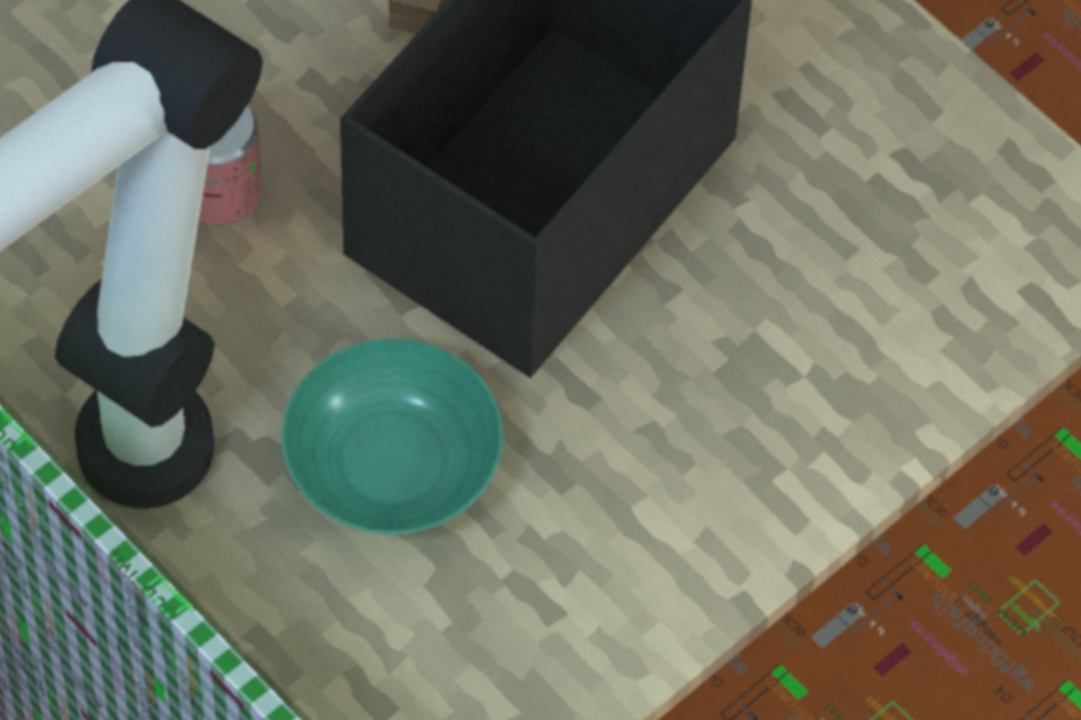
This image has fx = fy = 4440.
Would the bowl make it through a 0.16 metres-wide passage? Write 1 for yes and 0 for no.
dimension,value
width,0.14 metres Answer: 1
